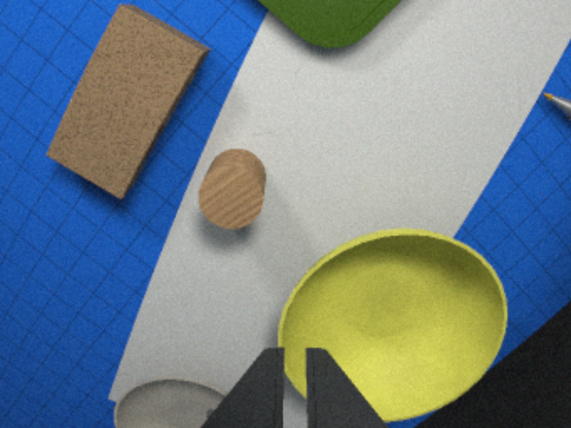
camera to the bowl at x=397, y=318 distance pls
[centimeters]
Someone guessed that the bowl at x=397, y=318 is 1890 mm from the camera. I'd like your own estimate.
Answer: 42.1 centimetres.
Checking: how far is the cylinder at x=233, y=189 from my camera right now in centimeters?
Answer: 33.2 centimetres.
